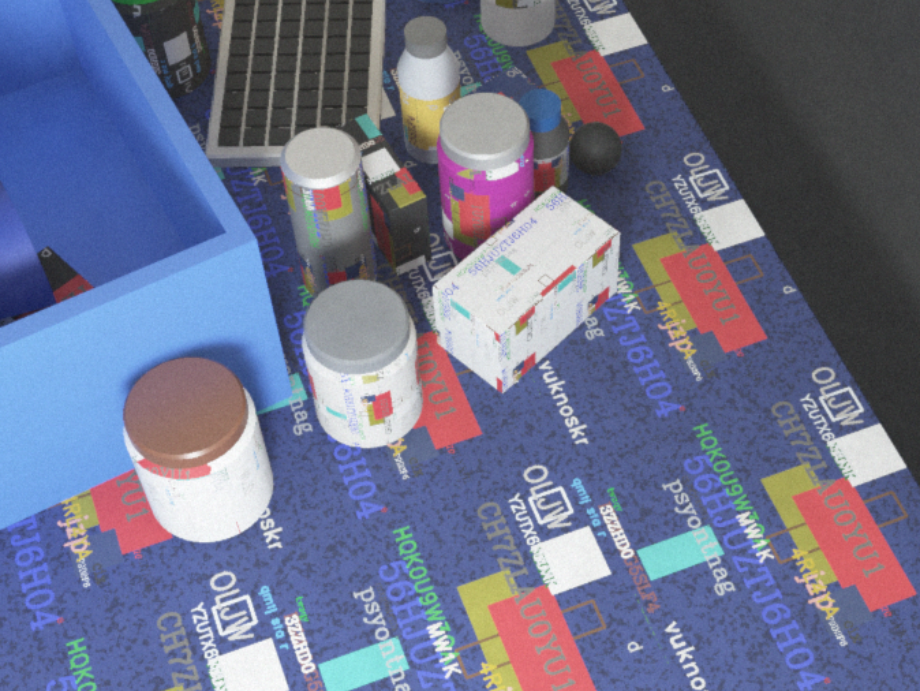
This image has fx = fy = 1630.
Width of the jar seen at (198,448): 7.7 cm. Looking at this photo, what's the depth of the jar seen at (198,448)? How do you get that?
Real span = 7.7 cm (given)
Endpoints: (134, 466), (259, 432)
Span in pixels = √((259 - 134)² + (466 - 432)²) = 130 px
Depth = focal length × real span / span in pixels = 1630 × 7.7 / 130 = 96.5 cm
